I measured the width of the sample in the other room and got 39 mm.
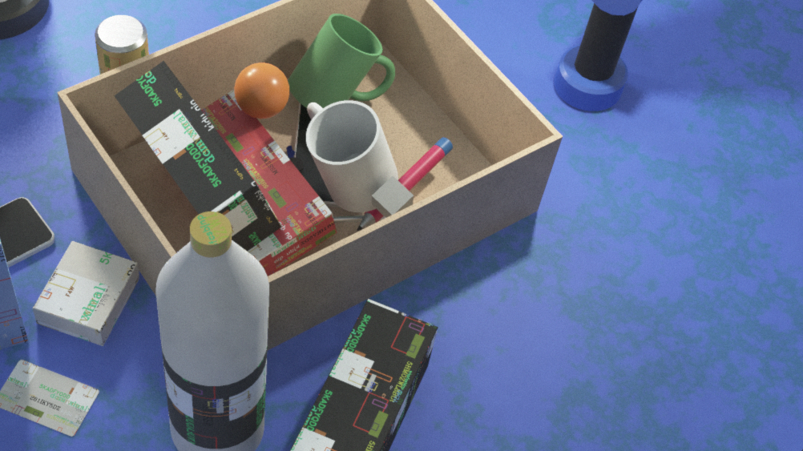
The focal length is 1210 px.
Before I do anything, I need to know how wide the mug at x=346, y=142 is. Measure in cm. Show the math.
Depth ≈ 115.5 cm
Edges: (317, 165), (385, 140)
Apparent size = √((385 − 317)² + (165 − 140)²) = 72 px
Real size = depth × apparent size / focal length = 115.5 × 72 / 1210 = 6.9 cm
